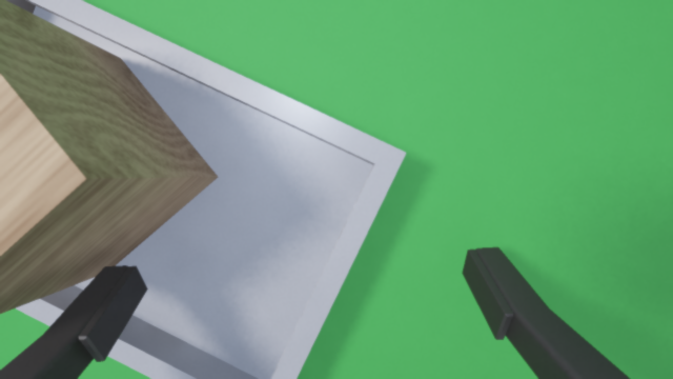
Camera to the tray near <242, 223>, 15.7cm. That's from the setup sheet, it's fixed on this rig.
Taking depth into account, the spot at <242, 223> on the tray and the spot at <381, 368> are 10.2cm apart.
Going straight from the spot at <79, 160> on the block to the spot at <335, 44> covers 11.7cm.
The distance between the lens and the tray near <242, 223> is 15.7cm.
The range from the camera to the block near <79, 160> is 8.2cm.
